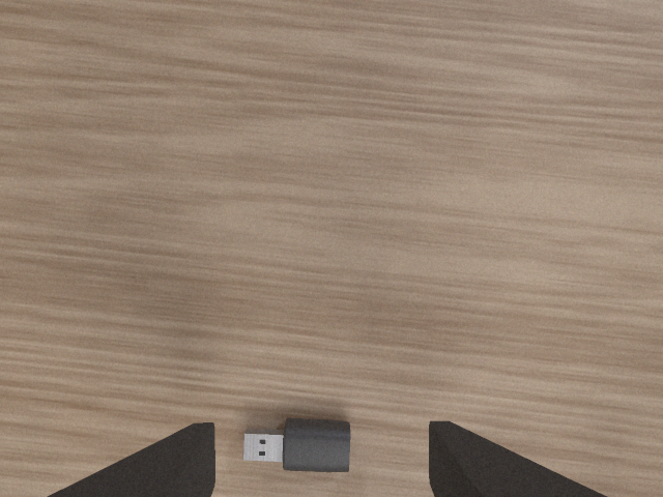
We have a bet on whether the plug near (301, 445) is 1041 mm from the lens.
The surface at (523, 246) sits 164 mm from the camera.
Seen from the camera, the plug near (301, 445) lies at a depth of 154 mm.
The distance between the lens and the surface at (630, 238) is 165 mm.
